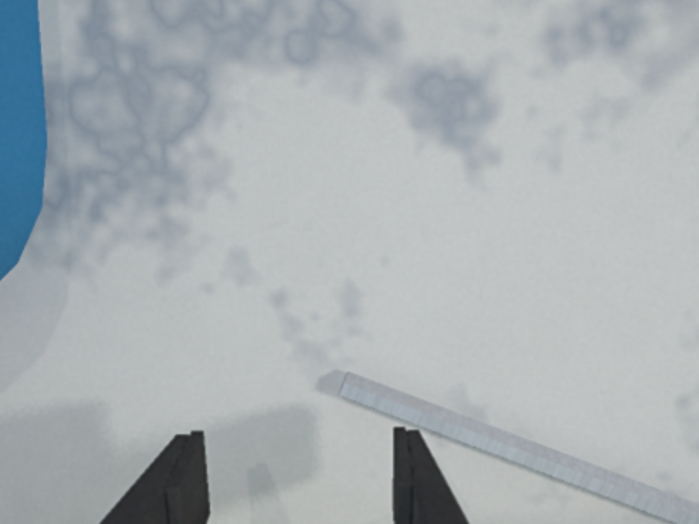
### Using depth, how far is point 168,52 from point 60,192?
~34 mm

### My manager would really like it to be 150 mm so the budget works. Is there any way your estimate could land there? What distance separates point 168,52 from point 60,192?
~34 mm

